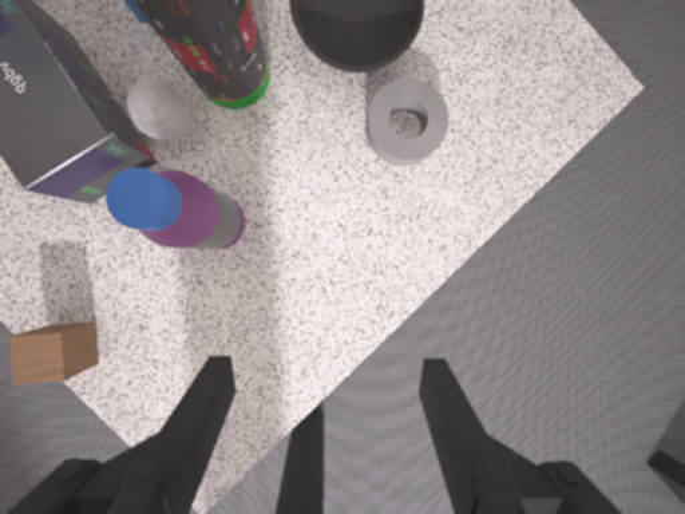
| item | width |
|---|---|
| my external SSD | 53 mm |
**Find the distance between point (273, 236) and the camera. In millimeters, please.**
267 mm.

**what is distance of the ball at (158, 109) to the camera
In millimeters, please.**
222 mm.

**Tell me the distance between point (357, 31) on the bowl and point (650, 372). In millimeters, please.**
1293 mm.

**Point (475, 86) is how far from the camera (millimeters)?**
275 mm.

